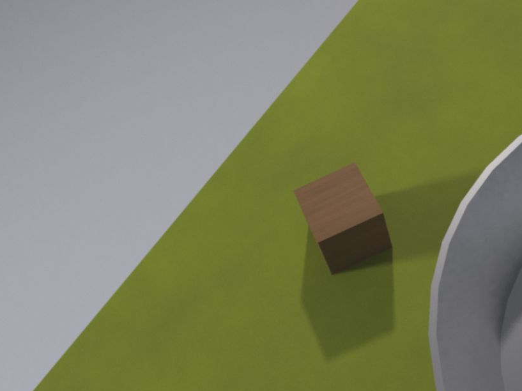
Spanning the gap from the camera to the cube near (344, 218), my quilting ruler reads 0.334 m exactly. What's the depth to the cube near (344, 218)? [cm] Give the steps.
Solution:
Depth = 33.4 cm, as given
There's nothing to calculate: the depth is 33.4 cm.
